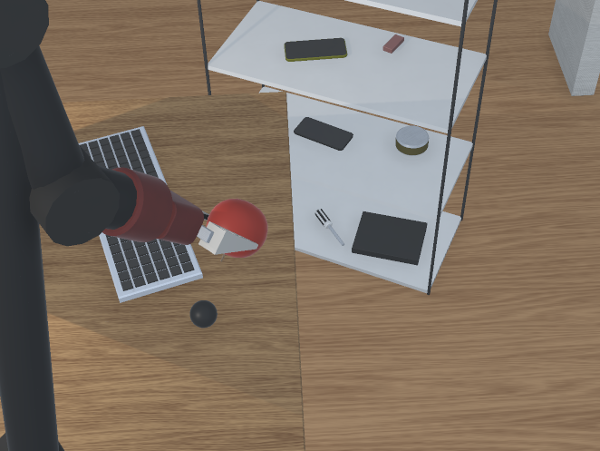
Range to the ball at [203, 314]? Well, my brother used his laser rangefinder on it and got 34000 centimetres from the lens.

That 34000 centimetres doesn't fit this picture. I'd estimate 132.9 centimetres.

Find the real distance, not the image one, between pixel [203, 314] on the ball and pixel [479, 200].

157.2 centimetres

